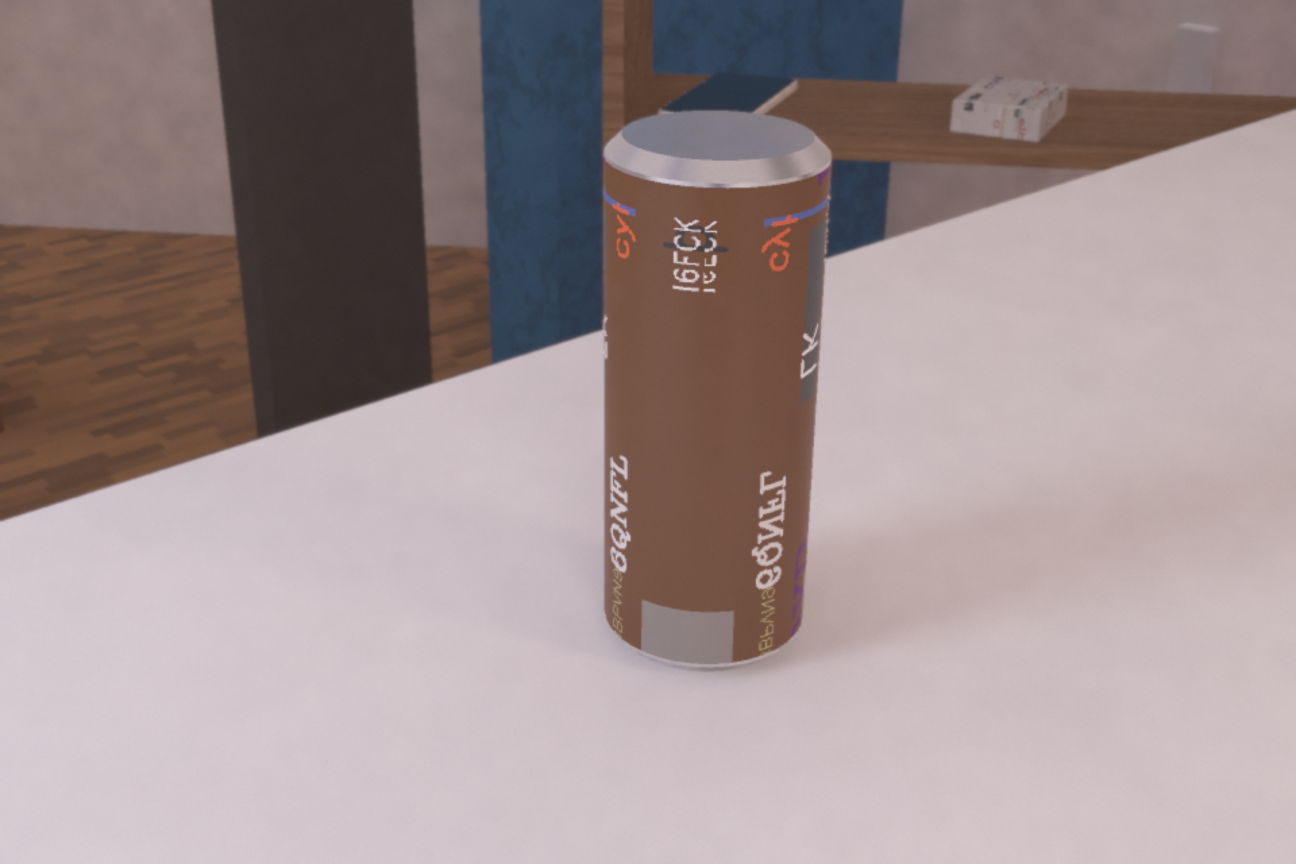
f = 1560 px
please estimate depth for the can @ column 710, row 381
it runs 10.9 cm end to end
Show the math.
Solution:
Real size ≈ 10.9 cm (given)
Endpoints: (717, 111), (717, 670)
Size in the image = 670 - 111 = 559 px
Distance = focal length · real size / size in the image = 1560 · 10.9 / 559 = 30.4 cm
